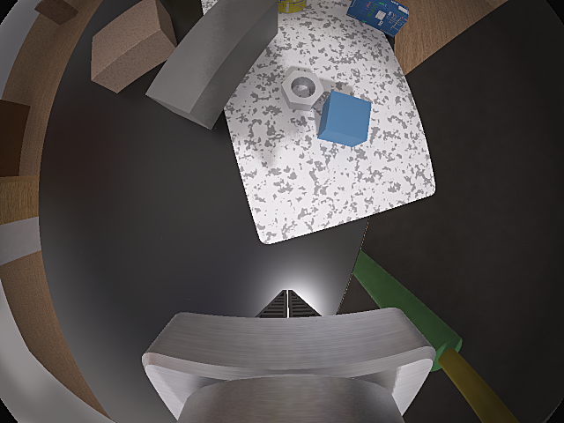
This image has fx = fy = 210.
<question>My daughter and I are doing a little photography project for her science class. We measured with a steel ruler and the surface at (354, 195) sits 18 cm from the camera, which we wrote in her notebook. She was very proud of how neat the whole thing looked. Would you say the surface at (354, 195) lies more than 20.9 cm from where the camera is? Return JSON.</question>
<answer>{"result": false}</answer>
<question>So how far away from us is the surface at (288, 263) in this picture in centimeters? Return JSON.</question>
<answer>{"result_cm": 18.9}</answer>
